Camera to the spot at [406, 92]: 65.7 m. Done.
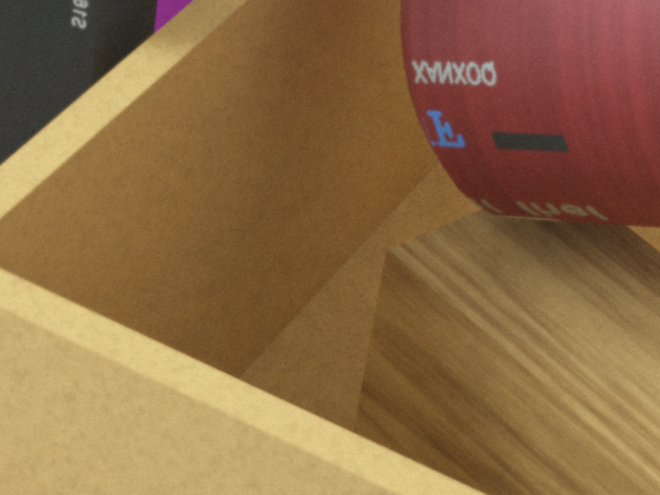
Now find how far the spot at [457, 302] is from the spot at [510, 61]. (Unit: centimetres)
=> ~5.7 centimeters
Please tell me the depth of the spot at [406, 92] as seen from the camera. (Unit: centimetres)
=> It looks closer to 65.7 centimeters, so I'd double-check that 65.7 m.
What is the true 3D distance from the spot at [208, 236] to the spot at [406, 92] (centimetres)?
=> ~10 centimeters
